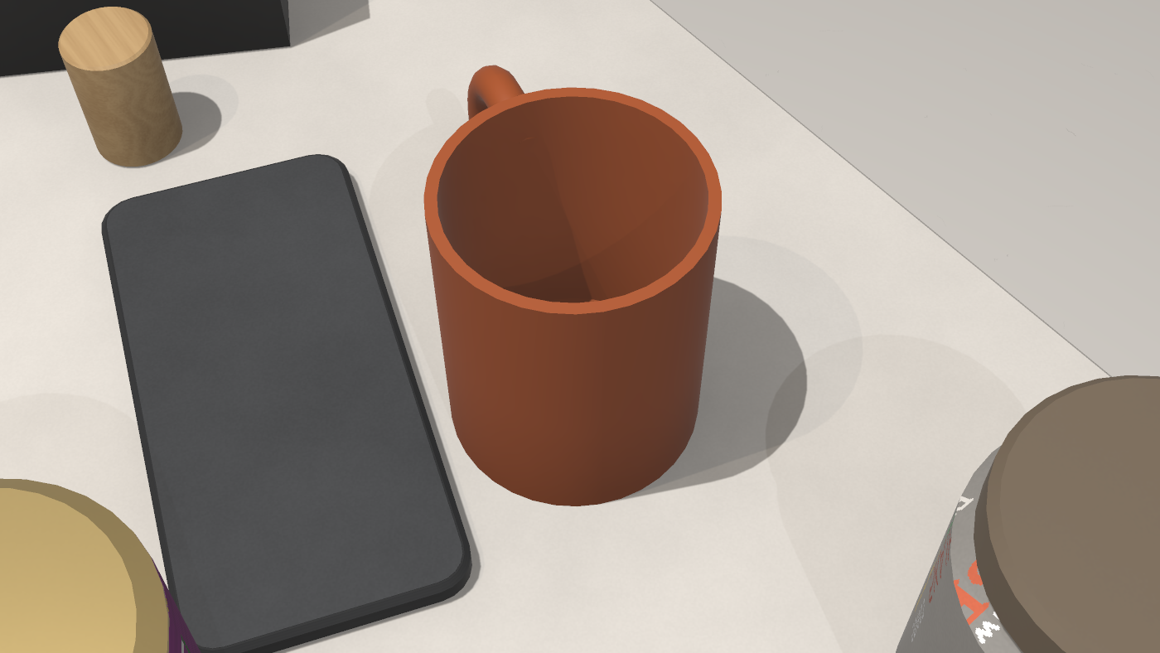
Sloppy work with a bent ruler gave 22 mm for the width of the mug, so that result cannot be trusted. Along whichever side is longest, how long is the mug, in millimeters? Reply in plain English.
It's about 106 mm long.
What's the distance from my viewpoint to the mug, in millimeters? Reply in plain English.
Depth: 395 mm.
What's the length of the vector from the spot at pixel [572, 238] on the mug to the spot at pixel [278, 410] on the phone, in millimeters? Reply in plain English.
My estimate is 90 mm.
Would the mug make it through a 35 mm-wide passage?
Nope.
